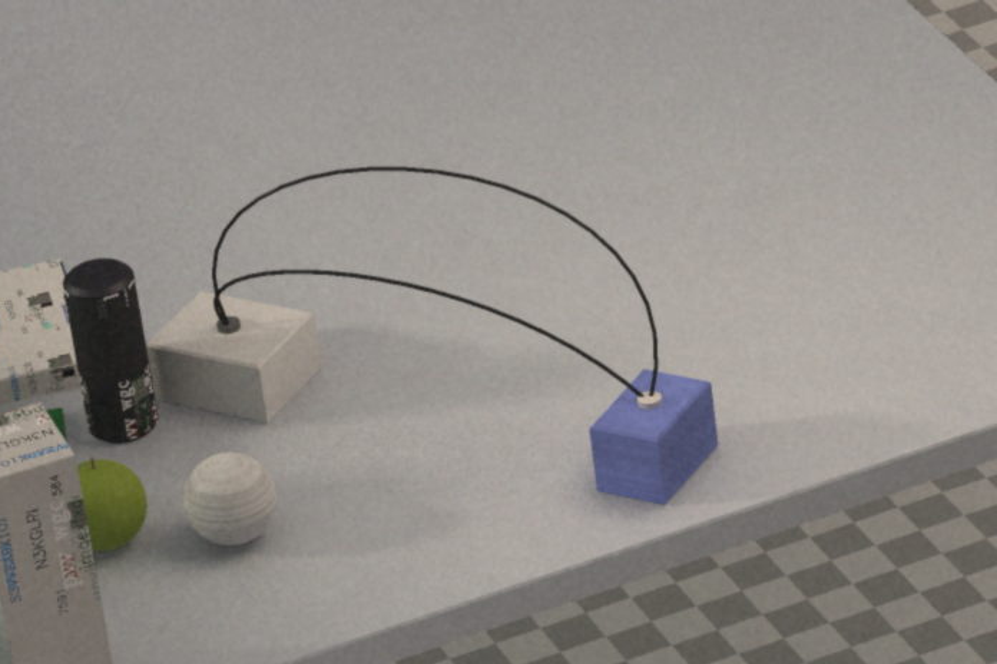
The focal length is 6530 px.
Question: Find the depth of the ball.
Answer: It's 4.66 meters away.

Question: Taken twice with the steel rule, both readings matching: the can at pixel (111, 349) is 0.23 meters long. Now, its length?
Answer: I'll go with the given 0.23 meters.

